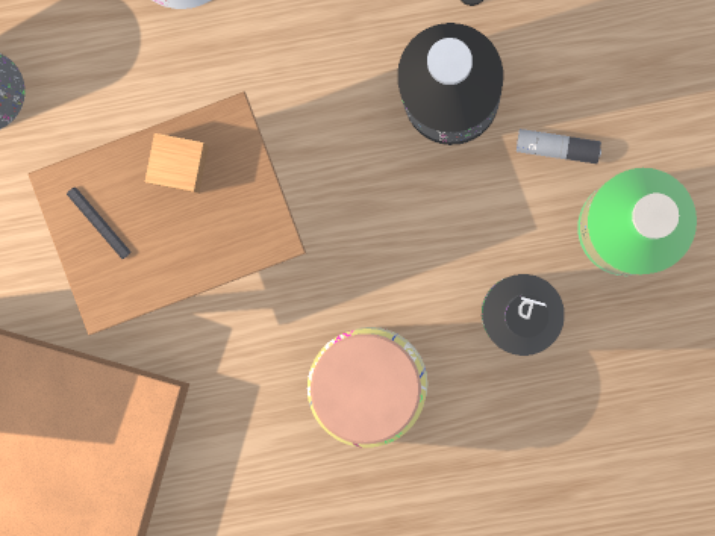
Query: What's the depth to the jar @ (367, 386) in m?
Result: 1.8 metres
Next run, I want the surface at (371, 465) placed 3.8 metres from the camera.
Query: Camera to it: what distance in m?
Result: 1.9 metres
